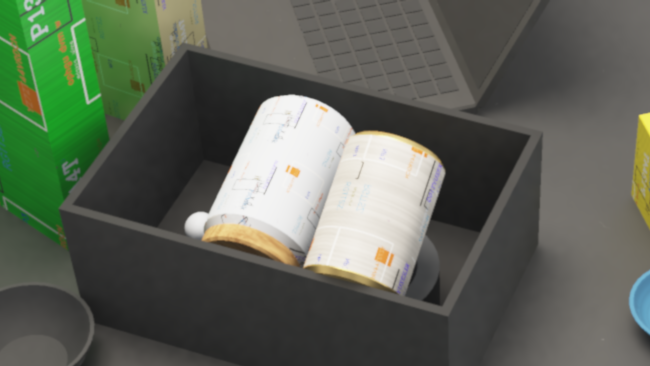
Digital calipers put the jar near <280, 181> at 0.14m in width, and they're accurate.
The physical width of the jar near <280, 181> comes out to 0.14m.
